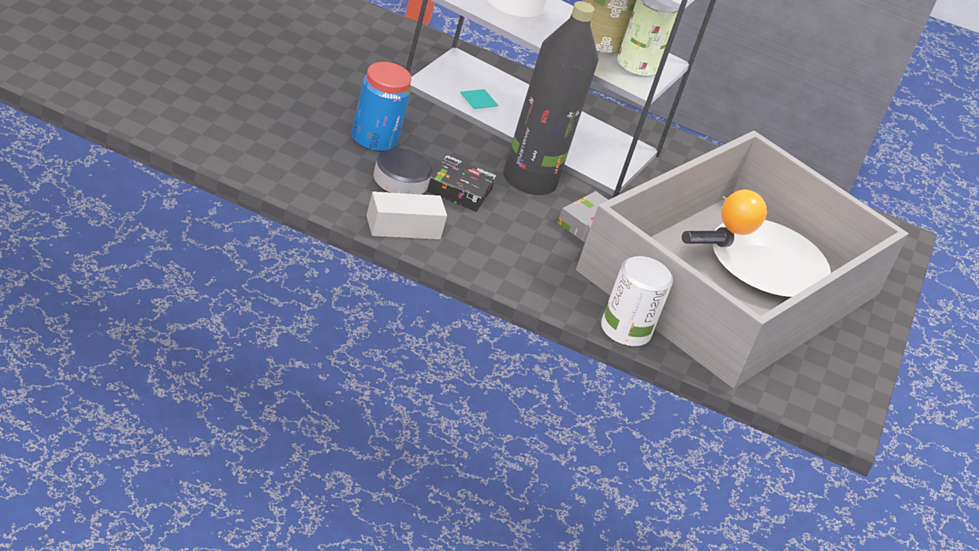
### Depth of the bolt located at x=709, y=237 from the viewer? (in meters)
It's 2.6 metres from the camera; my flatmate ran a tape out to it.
2.6 m

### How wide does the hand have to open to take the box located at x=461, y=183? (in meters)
0.09 m

